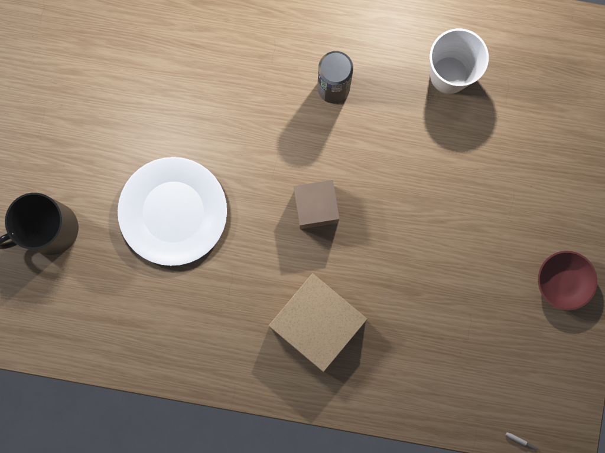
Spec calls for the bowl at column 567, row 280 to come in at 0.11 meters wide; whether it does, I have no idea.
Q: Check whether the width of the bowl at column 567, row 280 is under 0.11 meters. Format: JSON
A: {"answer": true}
